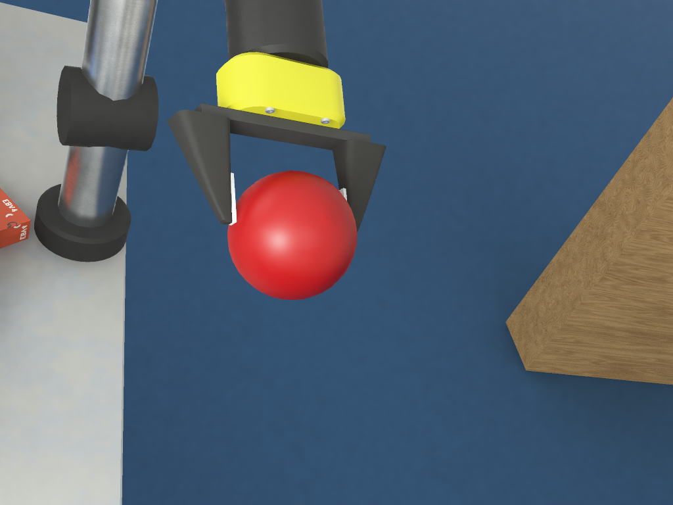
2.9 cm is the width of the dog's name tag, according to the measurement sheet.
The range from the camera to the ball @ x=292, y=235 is 37.8 cm.
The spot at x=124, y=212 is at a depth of 87.4 cm.
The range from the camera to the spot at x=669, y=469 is 206.2 cm.
